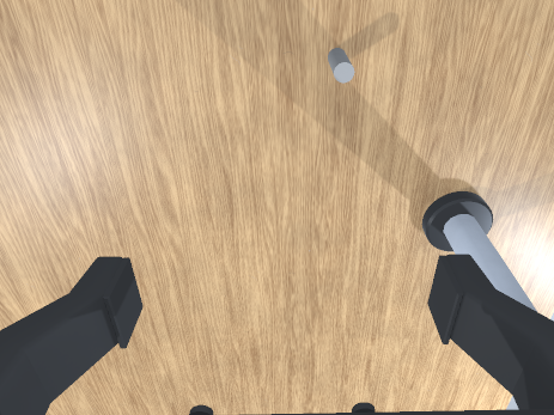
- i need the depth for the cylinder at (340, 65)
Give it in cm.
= 36.3
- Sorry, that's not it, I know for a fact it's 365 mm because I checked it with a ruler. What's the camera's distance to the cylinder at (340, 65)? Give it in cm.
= 36.5
